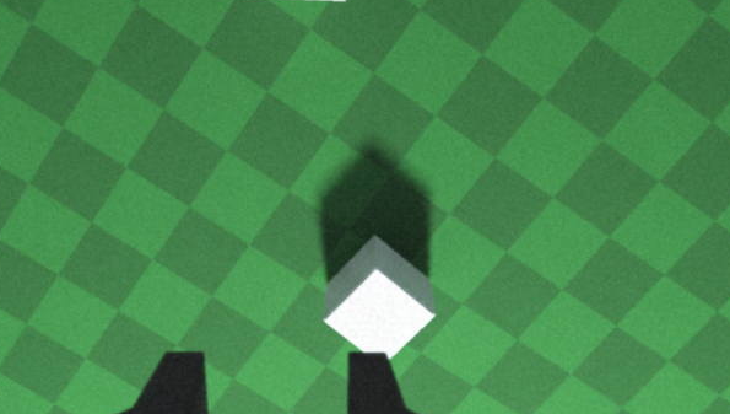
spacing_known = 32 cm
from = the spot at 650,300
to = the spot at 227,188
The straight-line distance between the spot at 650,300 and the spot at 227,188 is 32 cm.
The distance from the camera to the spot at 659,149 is 60 cm.
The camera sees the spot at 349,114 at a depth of 59 cm.
